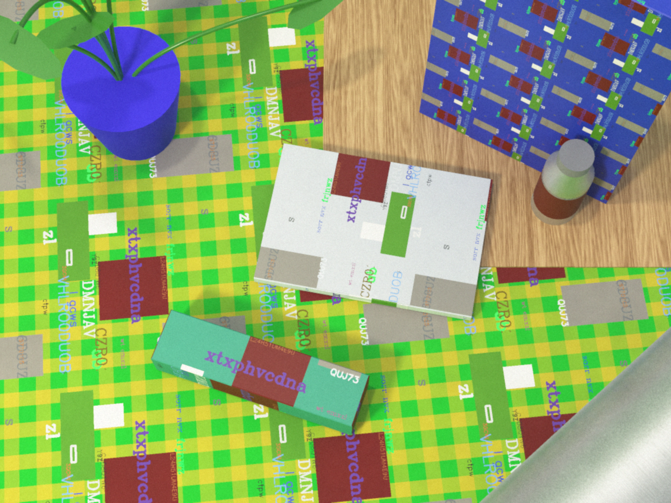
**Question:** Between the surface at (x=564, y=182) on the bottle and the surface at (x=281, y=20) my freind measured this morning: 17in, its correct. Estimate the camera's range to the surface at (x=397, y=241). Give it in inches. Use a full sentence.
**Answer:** The surface at (x=397, y=241) has a depth from the camera of 54in.

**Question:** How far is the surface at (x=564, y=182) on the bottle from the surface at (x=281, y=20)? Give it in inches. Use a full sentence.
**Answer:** Measured point to point, the surface at (x=564, y=182) on the bottle and the surface at (x=281, y=20) are 17in apart.

